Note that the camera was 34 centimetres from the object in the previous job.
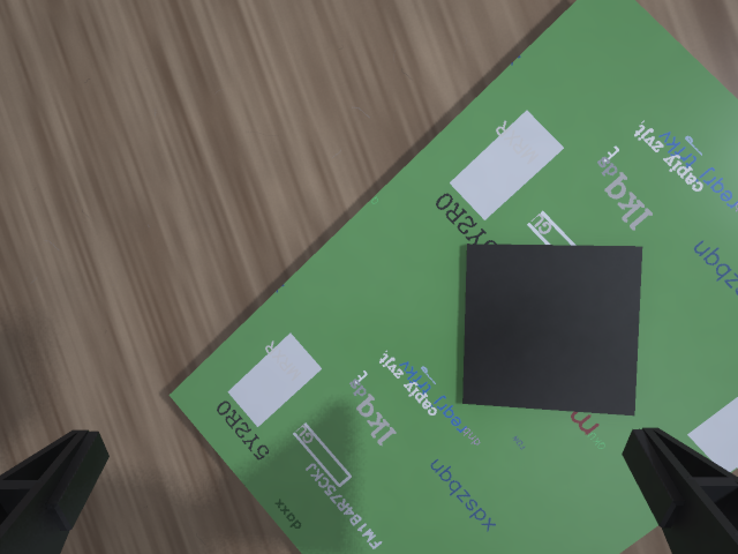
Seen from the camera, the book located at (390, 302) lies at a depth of 18.8 centimetres.
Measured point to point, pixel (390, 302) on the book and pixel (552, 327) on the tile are 5.9 centimetres apart.
